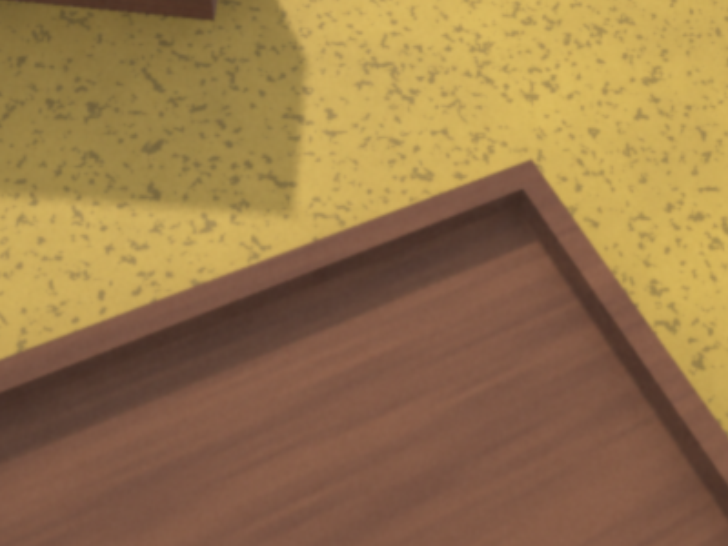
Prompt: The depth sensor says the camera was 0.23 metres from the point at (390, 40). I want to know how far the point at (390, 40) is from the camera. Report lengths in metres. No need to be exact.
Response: 0.23 metres.

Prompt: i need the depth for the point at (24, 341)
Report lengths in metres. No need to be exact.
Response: 0.18 metres.

